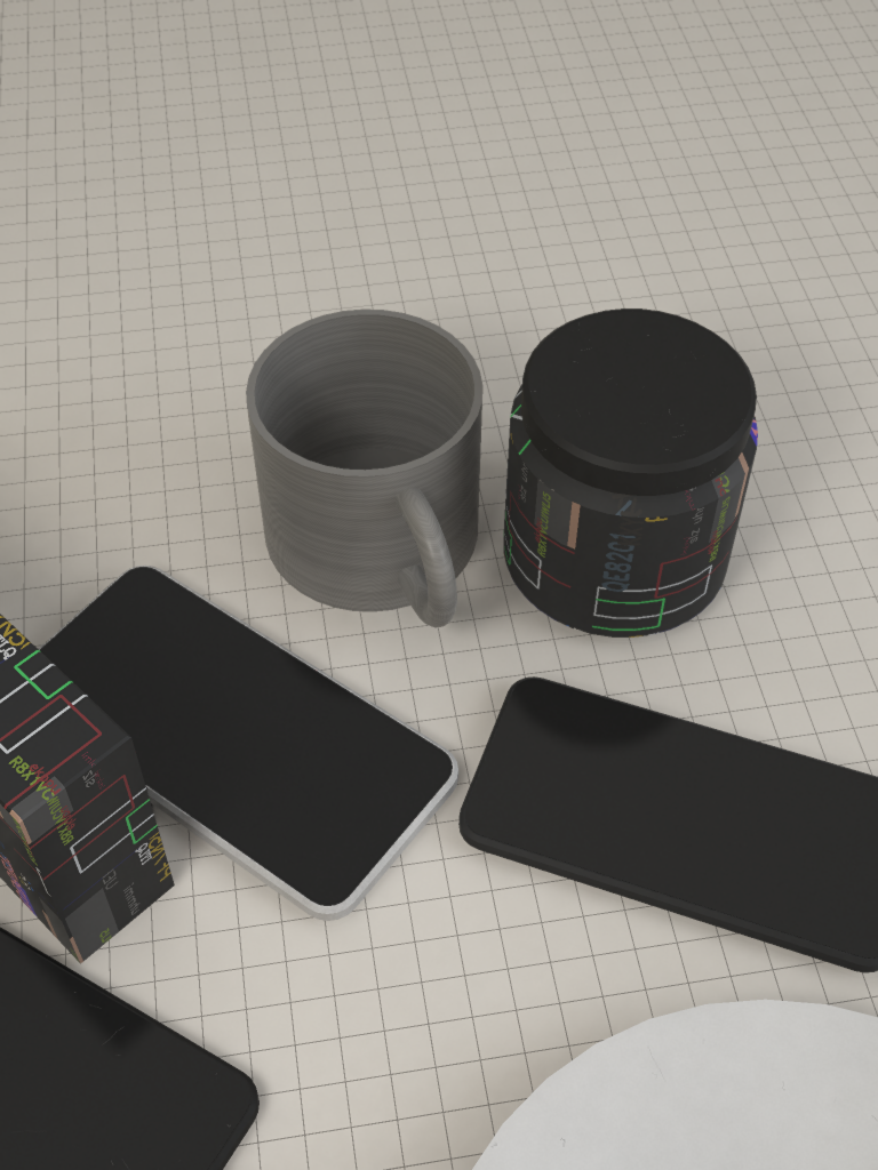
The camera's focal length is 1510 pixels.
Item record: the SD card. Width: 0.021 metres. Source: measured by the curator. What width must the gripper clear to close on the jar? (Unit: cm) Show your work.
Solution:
Distance from the camera ≈ 52.6 cm
Edges: (509, 443), (743, 501)
Span in pixels = √((743 − 509)² + (501 − 443)²) = 241 px
Physical span = distance from the camera × span in pixels / focal length = 52.6 × 241 / 1510 = 8.4 cm
